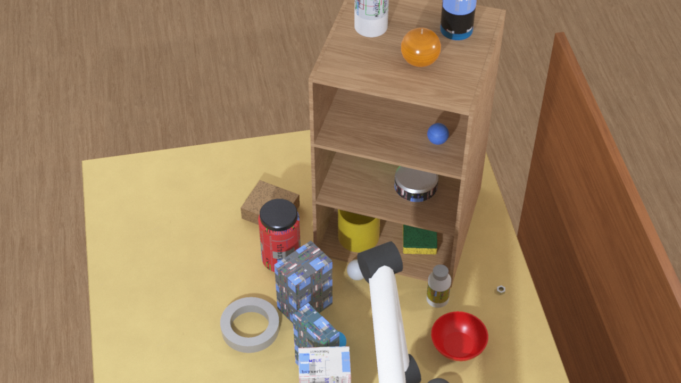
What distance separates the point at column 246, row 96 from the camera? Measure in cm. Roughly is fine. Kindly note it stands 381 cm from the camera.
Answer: 381
